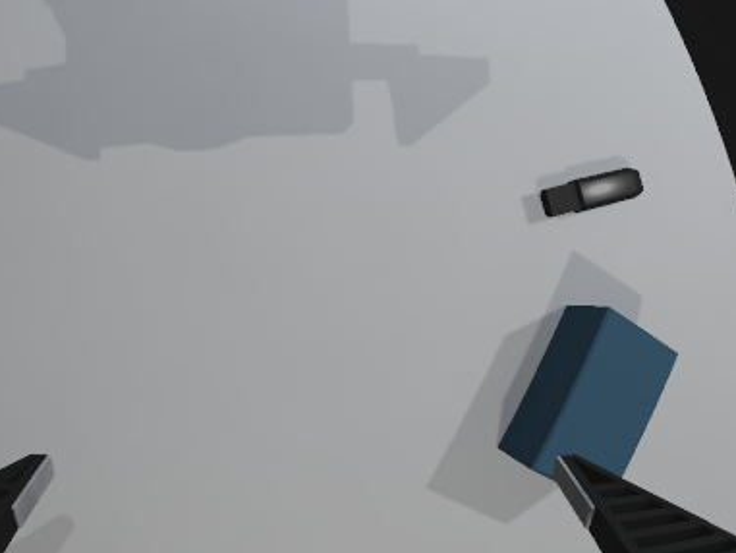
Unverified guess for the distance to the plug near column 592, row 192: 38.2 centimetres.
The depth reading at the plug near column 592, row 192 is 25.7 centimetres.
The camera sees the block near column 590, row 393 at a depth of 22.5 centimetres.
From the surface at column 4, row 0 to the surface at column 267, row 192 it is 16.6 centimetres.
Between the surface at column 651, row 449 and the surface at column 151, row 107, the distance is 29.4 centimetres.
